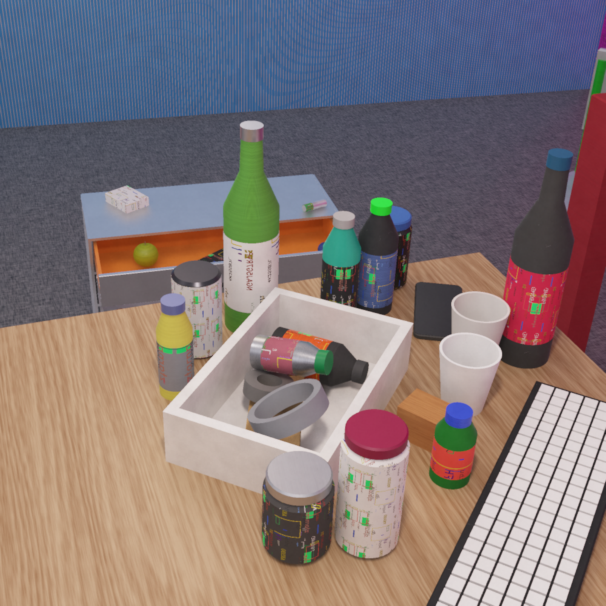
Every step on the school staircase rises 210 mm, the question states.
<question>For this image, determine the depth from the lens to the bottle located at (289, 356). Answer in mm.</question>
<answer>1118 mm.</answer>
